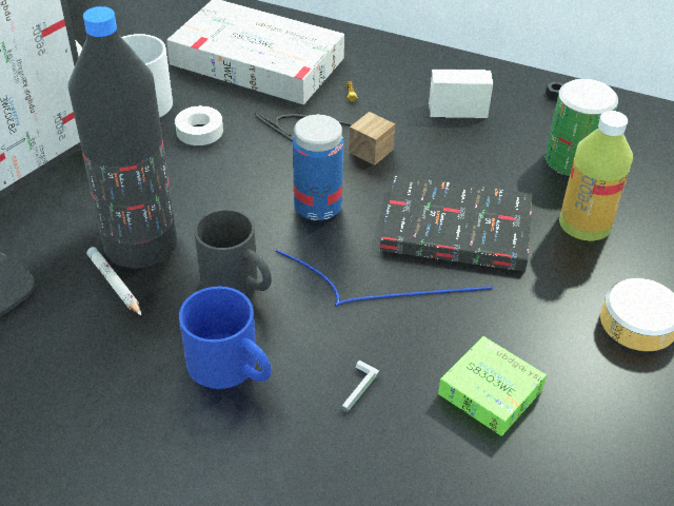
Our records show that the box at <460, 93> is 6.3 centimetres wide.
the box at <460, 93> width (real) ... 6.3 centimetres
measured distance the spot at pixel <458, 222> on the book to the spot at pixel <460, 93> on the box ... 18 centimetres
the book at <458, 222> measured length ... 13 centimetres
